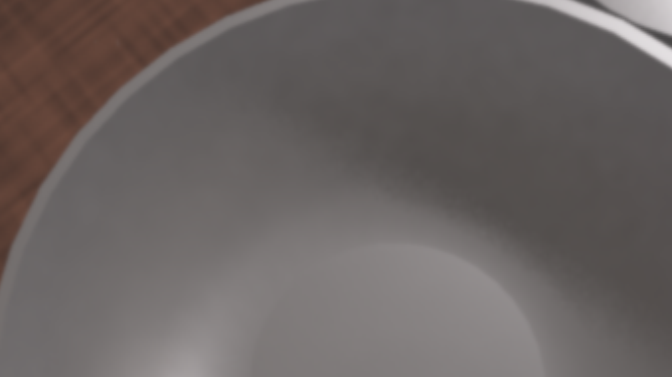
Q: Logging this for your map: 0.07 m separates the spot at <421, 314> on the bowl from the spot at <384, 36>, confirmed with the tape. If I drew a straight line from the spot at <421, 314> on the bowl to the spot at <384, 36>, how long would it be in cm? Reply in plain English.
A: Measured point to point, the spot at <421, 314> on the bowl and the spot at <384, 36> are 7 centimeters apart.
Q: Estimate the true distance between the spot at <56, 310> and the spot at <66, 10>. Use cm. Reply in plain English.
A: Measured point to point, the spot at <56, 310> and the spot at <66, 10> are 11.3 centimeters apart.
